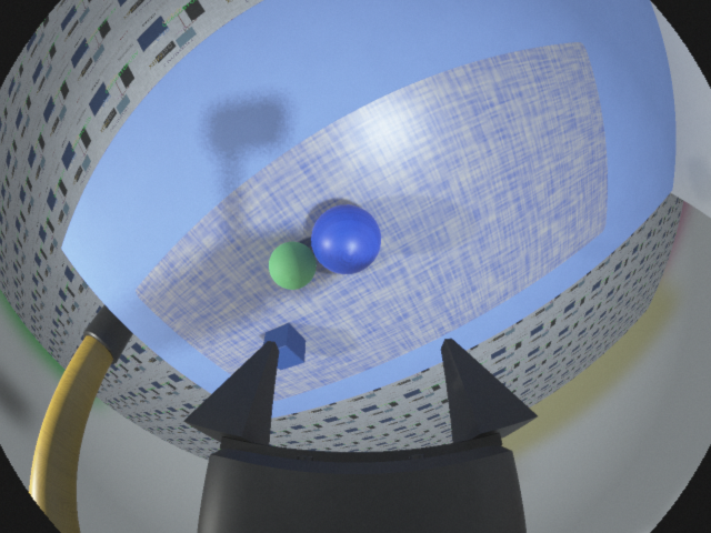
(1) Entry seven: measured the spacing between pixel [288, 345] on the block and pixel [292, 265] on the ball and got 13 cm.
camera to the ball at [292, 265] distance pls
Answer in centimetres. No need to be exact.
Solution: 23 cm
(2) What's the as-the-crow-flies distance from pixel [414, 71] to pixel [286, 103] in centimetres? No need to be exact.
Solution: 13 cm
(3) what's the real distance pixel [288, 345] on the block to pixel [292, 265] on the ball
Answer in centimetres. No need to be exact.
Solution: 13 cm
